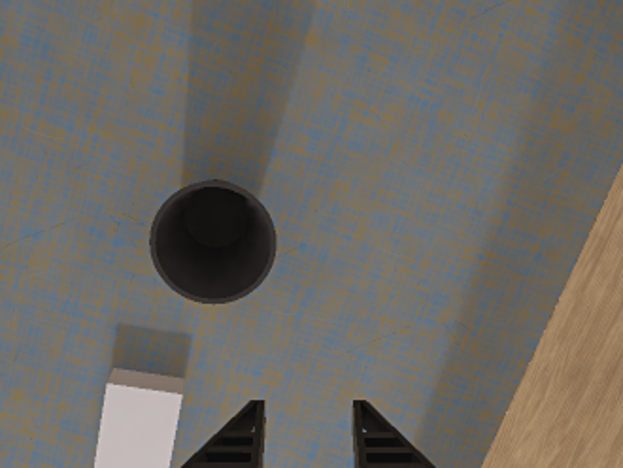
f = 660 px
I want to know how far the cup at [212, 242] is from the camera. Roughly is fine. 44 centimetres
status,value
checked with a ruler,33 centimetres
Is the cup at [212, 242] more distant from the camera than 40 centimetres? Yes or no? No
